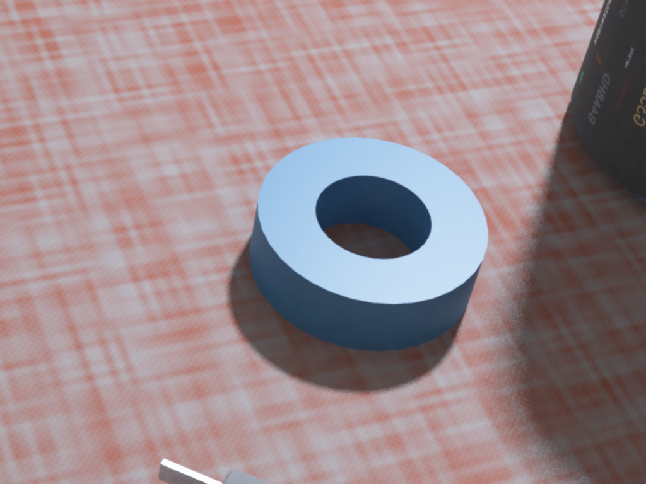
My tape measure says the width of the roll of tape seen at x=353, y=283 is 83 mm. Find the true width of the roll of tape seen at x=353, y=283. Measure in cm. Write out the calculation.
Physical size = 8.3 cm (given)
So the width is 8.3 cm.
